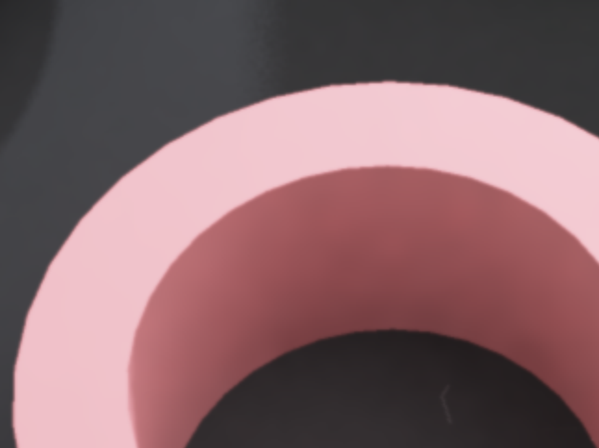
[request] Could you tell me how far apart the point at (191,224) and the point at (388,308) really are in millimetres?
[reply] 52
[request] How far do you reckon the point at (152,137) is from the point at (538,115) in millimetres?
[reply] 91
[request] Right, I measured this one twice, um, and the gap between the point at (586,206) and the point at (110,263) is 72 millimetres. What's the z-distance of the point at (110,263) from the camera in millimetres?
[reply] 309
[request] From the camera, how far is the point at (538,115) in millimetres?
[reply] 321
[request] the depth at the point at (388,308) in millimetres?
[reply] 349
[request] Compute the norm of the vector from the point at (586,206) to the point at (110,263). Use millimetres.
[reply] 72
